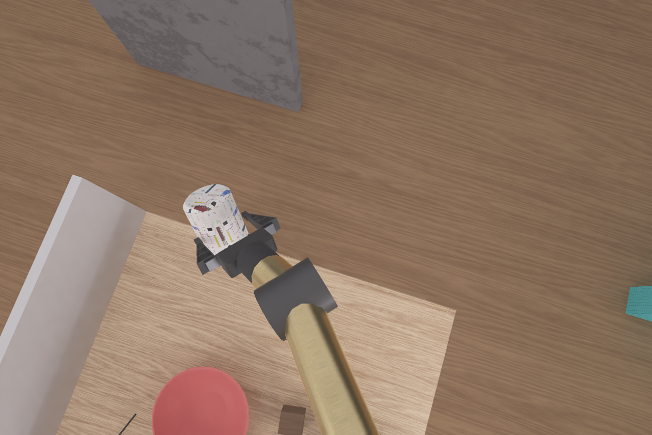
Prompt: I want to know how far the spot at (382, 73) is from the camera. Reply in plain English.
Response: 206.6 centimeters from the camera.

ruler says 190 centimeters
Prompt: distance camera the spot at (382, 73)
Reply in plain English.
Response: 190 centimeters, as you mentioned.

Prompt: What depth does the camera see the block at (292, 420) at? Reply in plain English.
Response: 78 centimeters from the camera.

